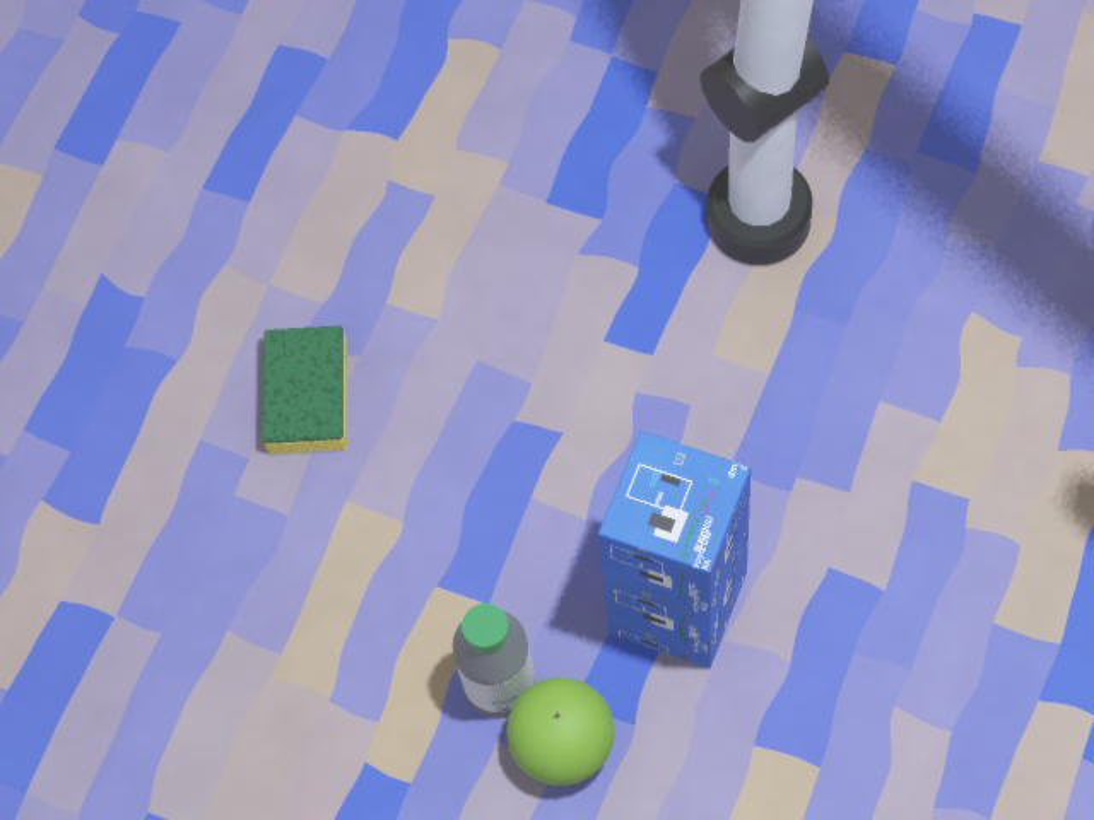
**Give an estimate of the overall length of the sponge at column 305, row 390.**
Roughly 9cm at its longest.

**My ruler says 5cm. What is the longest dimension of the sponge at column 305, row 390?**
It's 5cm long.

